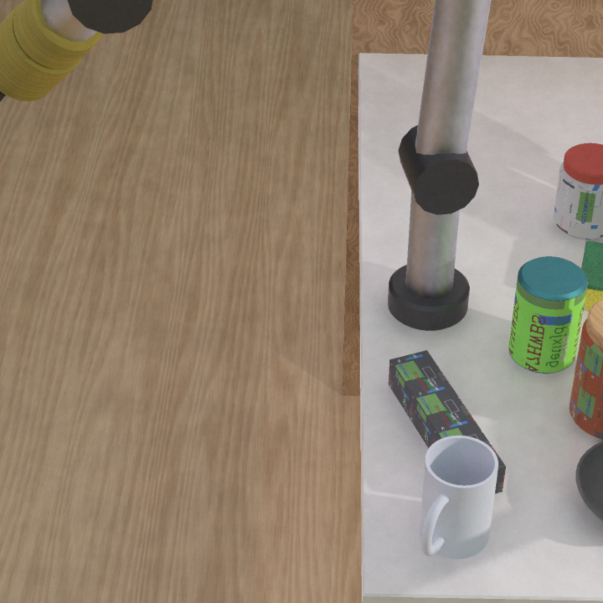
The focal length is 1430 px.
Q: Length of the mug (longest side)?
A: It's about 0.12 m long.
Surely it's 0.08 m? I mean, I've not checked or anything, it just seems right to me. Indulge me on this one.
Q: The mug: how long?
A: It measures roughly 0.12 m.
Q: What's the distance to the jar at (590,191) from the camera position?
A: It's about 1.7 m away.
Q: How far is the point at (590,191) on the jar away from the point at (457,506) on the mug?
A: It's about 0.54 m.
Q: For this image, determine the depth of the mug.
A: Roughly 1.31 m.
